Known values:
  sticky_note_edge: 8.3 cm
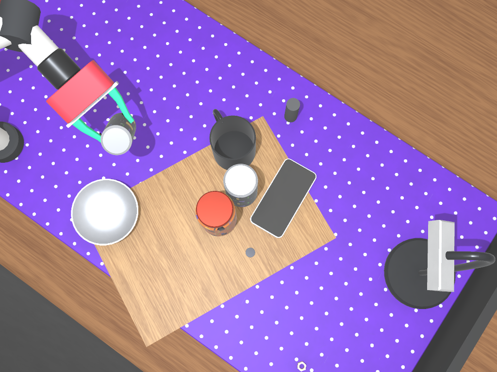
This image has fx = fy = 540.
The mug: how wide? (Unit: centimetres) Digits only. 9.9
